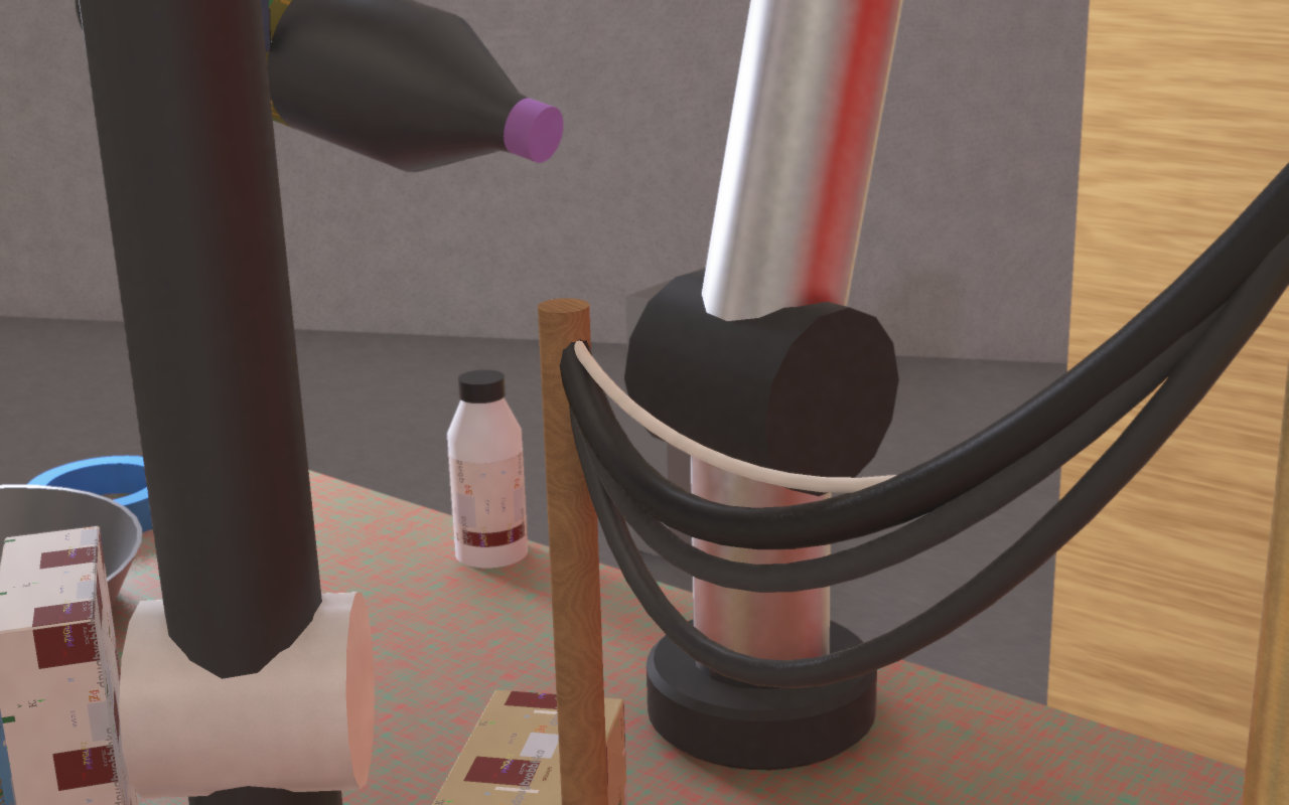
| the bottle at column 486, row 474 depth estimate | 43.5 inches |
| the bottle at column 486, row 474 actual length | 5.1 inches |
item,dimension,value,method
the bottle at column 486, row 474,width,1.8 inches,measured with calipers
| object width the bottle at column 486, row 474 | 1.8 inches |
